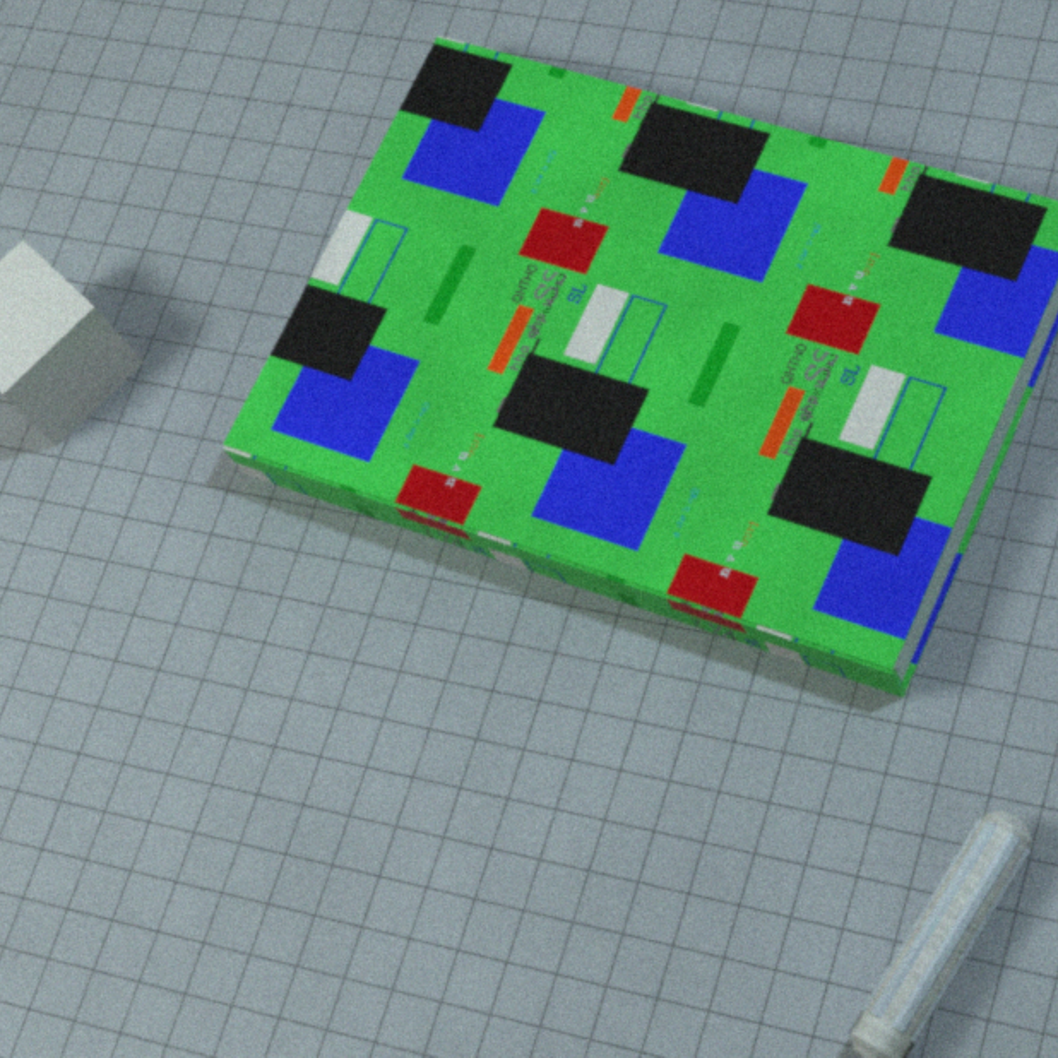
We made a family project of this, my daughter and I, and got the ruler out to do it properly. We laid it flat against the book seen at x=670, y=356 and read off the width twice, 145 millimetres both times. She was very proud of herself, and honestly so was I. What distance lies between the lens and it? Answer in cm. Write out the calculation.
Physical span ~ 14.5 cm (as stated)
Endpoints: (576, 586), (736, 115)
Span in pixels = sqrt((736 - 576)**2 + (586 - 115)**2) = 497 px
Focal length ~ 2900 px
Distance from the camera = focal length * physical span / span in pixels = 2900 * 14.5 / 497 = 84.6 cm
